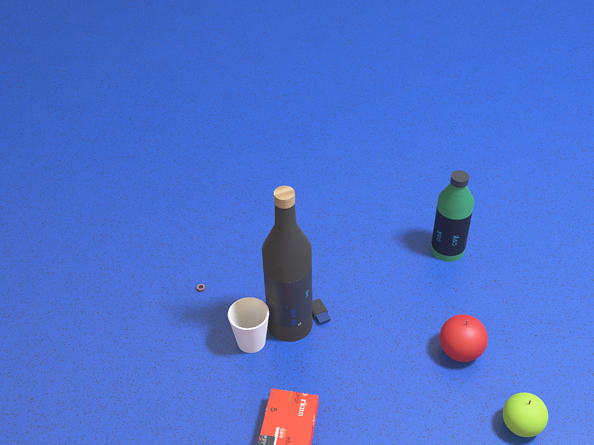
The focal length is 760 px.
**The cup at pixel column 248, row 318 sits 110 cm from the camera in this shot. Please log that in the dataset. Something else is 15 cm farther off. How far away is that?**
125 cm

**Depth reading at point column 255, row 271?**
About 120.1 cm

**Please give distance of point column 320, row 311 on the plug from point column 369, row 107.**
About 52.9 cm

